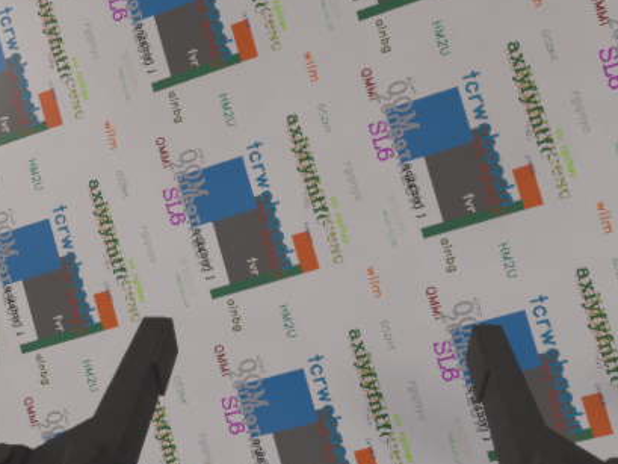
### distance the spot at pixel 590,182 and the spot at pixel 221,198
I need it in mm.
108 mm

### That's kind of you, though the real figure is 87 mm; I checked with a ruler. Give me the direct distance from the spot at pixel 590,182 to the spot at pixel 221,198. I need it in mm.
87 mm

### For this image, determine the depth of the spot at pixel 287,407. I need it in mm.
135 mm

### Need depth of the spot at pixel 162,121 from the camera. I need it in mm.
141 mm

